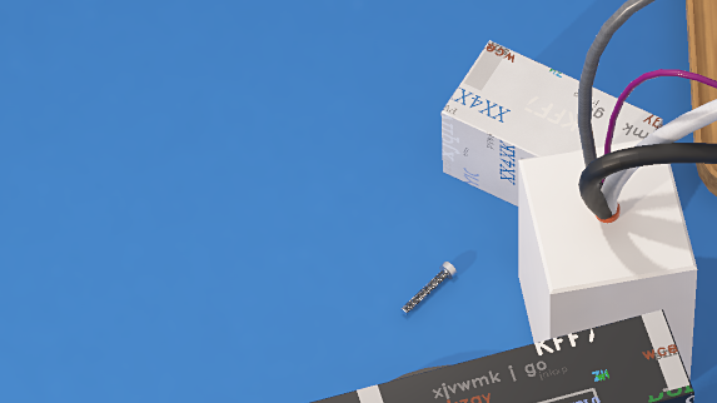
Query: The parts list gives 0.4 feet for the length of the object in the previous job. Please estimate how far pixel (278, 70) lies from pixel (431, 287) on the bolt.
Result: about 0.7 feet
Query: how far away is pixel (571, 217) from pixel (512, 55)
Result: about 0.6 feet
